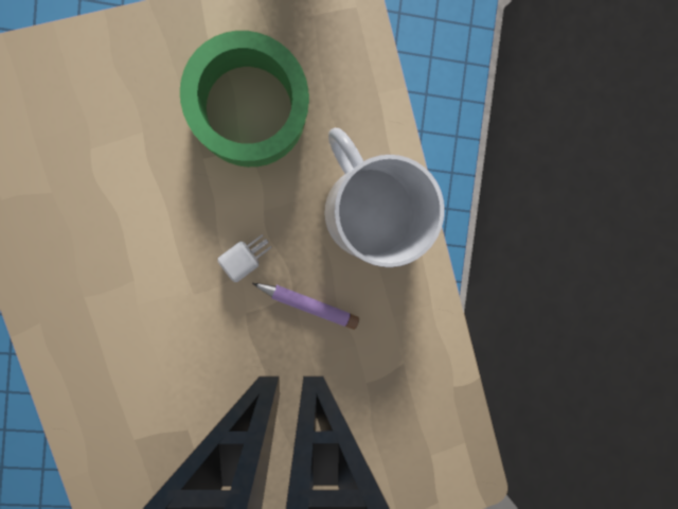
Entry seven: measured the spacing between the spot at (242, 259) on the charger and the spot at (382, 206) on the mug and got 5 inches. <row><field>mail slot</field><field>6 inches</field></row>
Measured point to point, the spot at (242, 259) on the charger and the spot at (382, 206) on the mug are 5 inches apart.
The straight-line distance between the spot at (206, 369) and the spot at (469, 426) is 10 inches.
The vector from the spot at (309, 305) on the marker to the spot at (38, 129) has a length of 10 inches.
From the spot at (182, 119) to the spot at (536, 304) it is 25 inches.
